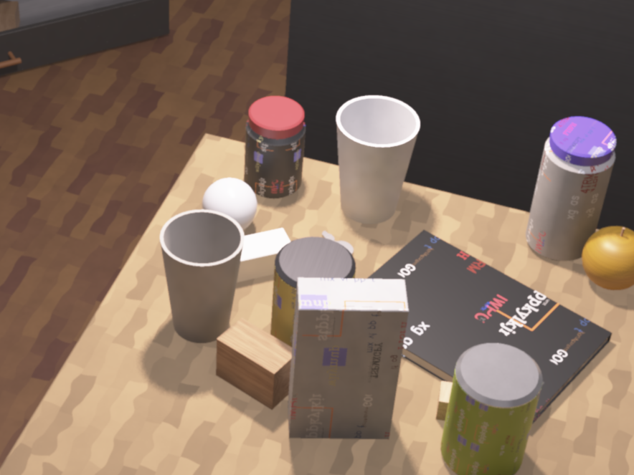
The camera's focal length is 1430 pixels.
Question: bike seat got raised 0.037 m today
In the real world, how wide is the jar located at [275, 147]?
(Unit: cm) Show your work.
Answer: Distance from the camera ≈ 148.8 cm
Endpoints: (245, 146), (303, 148)
Span in the image = √((303 − 245)² + (148 − 146)²) = 58 px
Real span = distance from the camera × span in the image ÷ focal length = 148.8 × 58 ÷ 1430 = 6.0 cm
